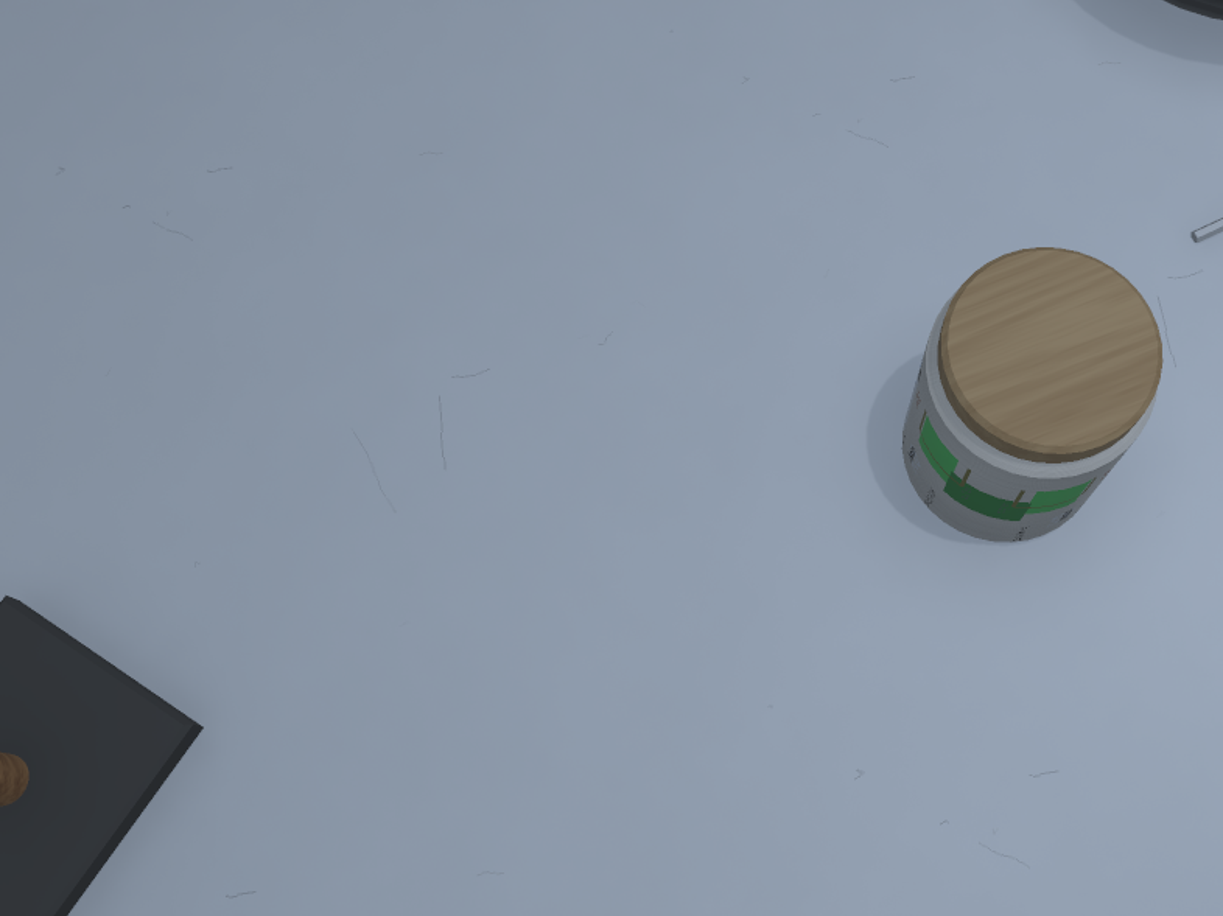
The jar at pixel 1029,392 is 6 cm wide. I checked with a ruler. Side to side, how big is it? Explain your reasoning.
True span ≈ 6.0 cm (given)
Answer: 6.0 cm
